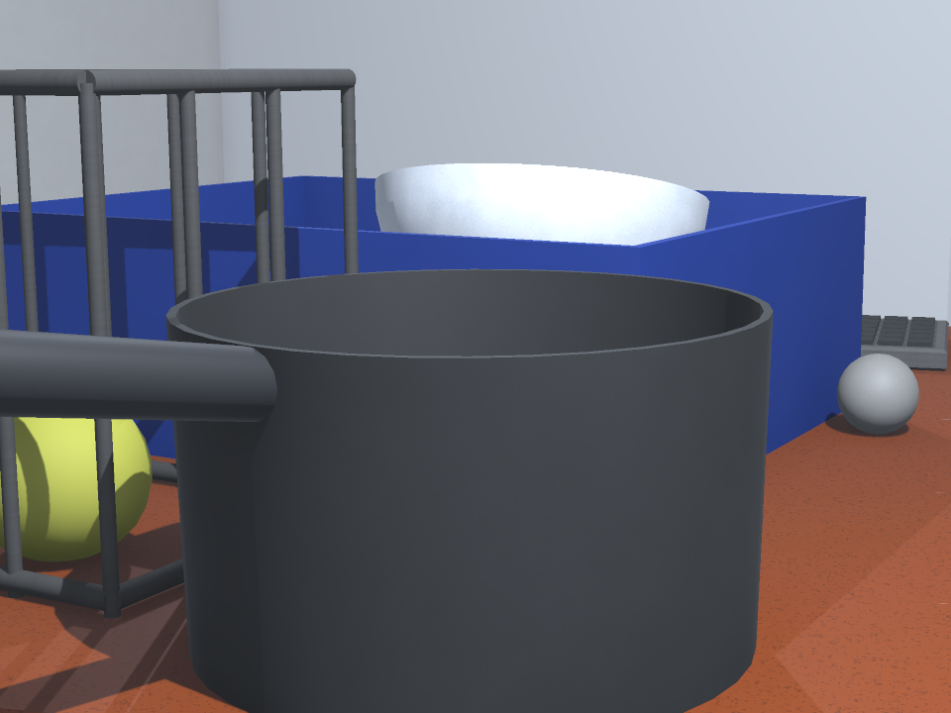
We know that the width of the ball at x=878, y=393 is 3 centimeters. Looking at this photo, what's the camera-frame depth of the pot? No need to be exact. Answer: 33 centimeters
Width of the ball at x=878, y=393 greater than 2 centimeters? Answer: yes
